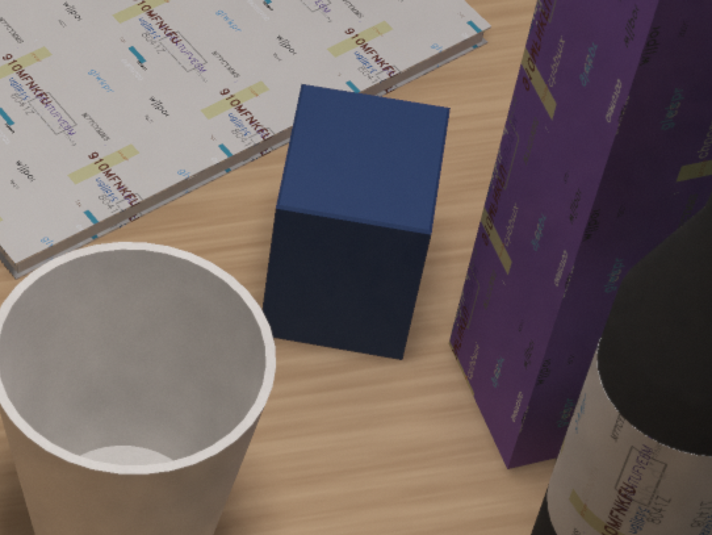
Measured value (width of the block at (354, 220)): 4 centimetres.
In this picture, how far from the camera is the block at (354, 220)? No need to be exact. The depth is 54 centimetres.
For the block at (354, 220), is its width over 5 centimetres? no
